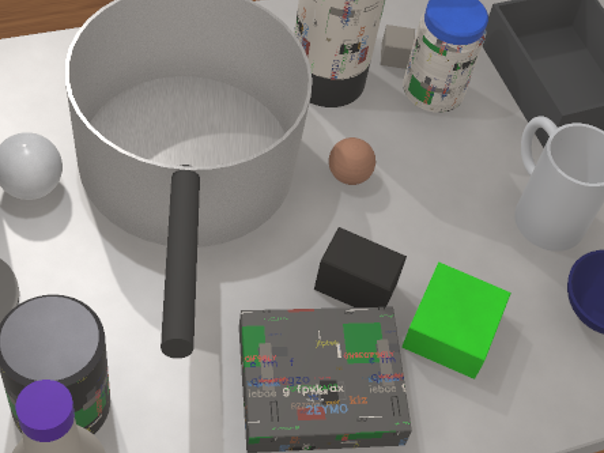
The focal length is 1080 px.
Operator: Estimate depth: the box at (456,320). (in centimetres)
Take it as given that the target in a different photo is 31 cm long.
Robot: 88.3
